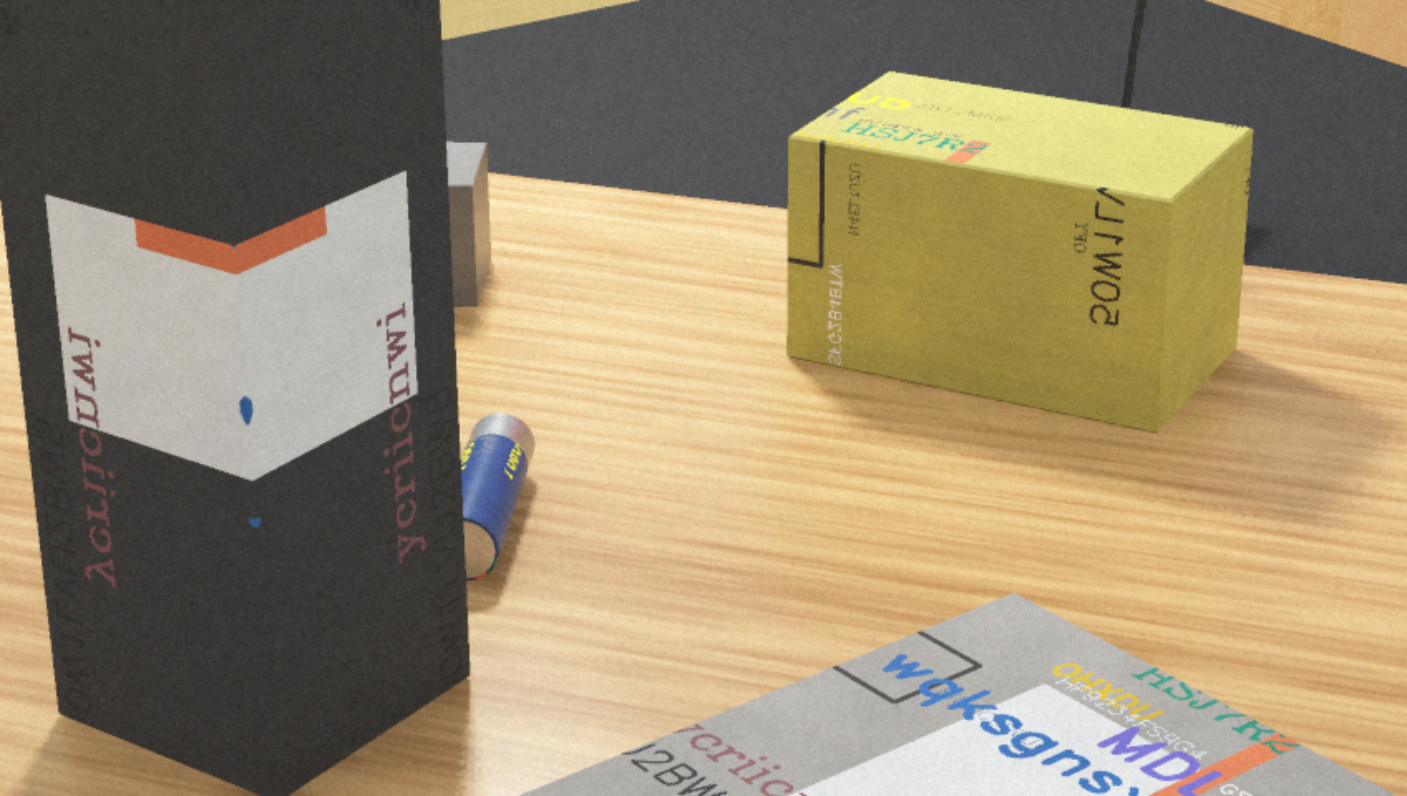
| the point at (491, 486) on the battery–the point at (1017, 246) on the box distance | 0.173 meters |
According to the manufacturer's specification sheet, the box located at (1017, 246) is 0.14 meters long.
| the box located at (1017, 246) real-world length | 0.14 meters |
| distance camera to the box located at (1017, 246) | 0.839 meters |
